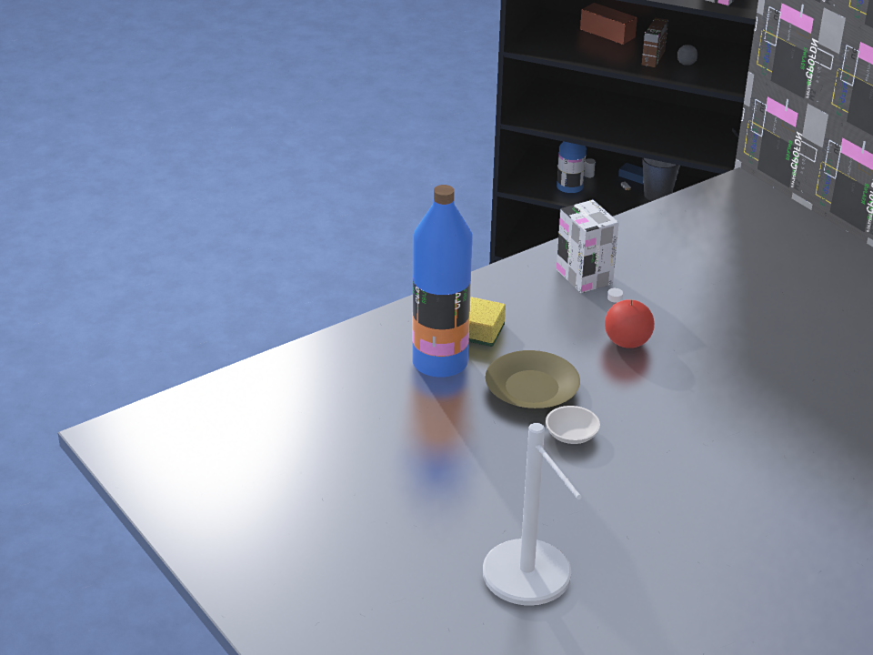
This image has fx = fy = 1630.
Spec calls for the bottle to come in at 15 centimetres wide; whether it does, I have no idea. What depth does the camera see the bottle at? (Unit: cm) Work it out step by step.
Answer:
Physical span ≈ 8.6 cm
Opposite edges: (413, 280), (470, 282)
Span in pixels = √((470 − 413)² + (282 − 280)²) = 57 px
Depth = focal length × physical span ÷ span in pixels = 1630 × 8.6 ÷ 57 = 245.9 cm
